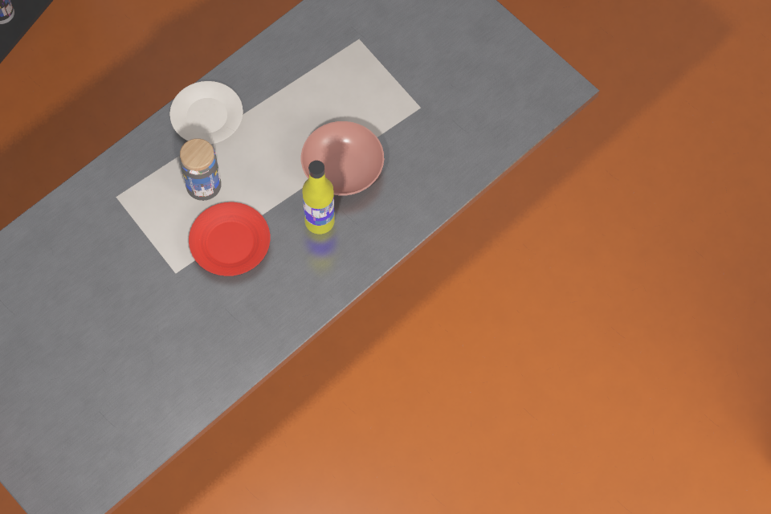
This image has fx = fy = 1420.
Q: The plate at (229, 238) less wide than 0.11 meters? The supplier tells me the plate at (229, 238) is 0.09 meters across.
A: Yep
